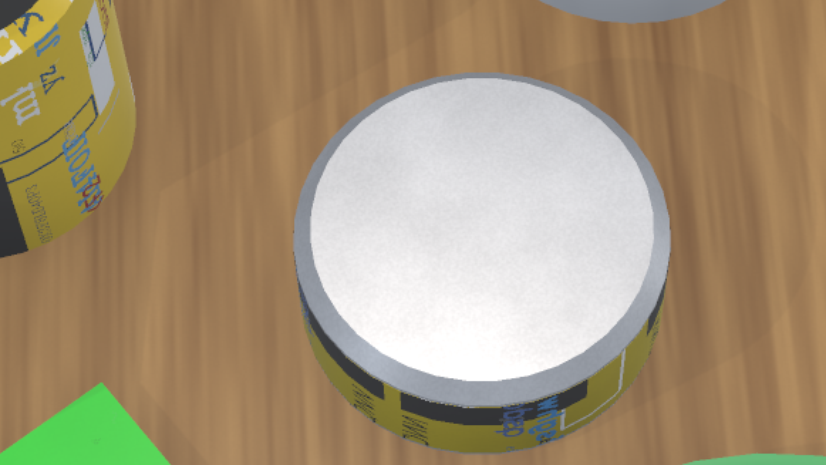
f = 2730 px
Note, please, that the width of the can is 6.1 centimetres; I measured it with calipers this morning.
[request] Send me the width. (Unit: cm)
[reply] 6.1
